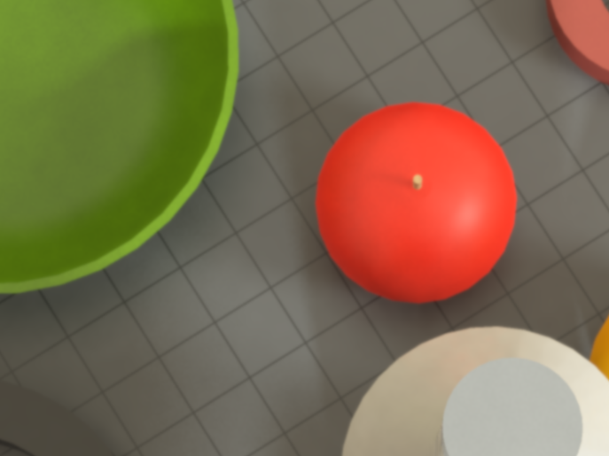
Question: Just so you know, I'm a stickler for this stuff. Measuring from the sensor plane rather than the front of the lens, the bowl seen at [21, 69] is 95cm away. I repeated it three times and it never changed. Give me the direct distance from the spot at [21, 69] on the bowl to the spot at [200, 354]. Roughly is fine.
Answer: 10cm

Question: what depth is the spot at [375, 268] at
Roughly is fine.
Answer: 90cm

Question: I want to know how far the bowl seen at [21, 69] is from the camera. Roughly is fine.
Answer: 95cm

